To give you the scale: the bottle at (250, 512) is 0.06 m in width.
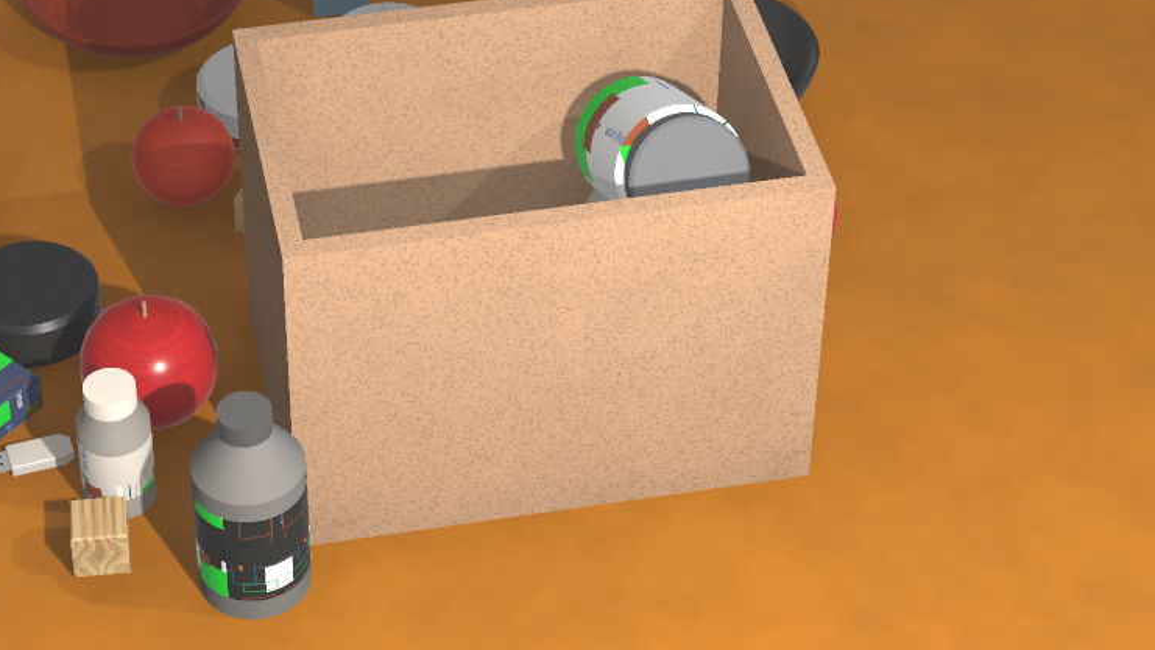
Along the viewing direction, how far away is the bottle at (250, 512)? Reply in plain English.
The camera is 1.62 m from the bottle at (250, 512).
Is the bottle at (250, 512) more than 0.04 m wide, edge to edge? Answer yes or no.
Yes.
